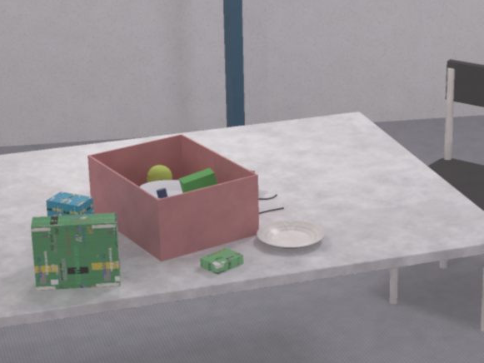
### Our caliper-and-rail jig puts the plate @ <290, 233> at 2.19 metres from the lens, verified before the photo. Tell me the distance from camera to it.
2.19 metres.

